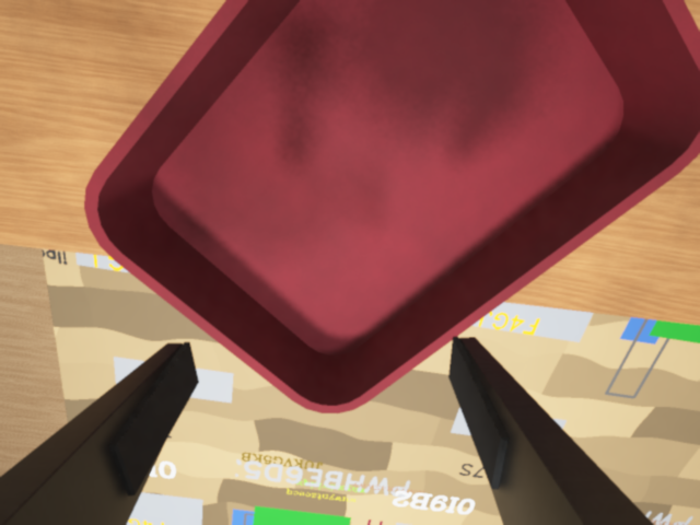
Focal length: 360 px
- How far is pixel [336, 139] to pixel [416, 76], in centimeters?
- 5.7 centimetres
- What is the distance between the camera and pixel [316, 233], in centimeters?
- 23.4 centimetres
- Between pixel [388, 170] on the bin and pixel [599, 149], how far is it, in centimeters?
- 12.7 centimetres
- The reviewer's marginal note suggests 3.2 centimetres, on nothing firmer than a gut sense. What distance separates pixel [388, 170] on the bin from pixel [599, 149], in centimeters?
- 12.7 centimetres
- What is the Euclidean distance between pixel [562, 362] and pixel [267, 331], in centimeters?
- 22.6 centimetres
